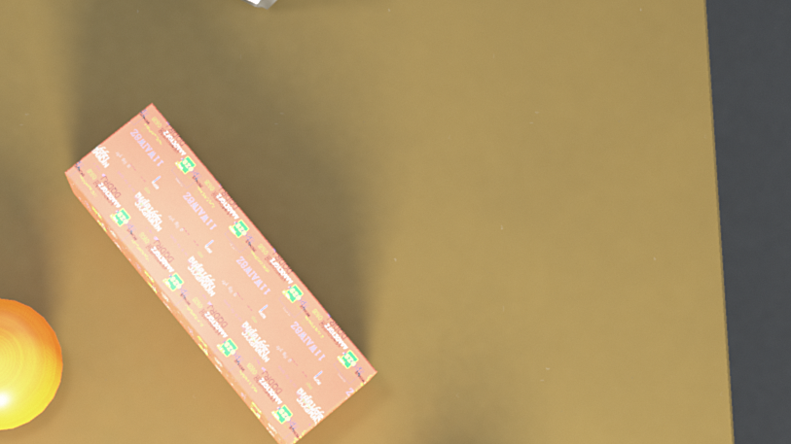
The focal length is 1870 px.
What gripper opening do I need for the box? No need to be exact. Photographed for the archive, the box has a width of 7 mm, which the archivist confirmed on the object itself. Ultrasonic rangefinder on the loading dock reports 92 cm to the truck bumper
It looks closer to 7 cm, so I'd double-check that 7 mm.
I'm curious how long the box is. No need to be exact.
Approximately 21 cm
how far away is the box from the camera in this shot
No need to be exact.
Approximately 113 cm
